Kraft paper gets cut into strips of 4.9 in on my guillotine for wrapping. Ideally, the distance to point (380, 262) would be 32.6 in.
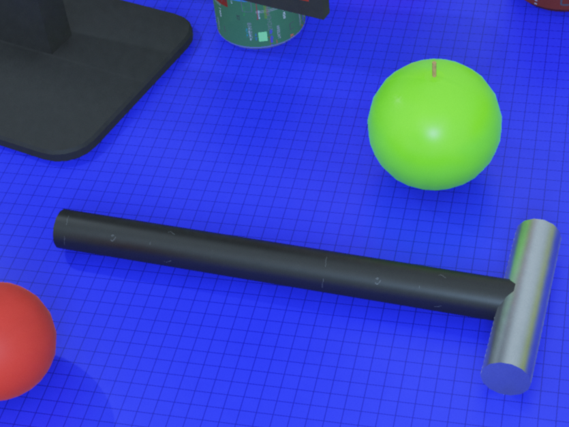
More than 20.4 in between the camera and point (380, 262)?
yes

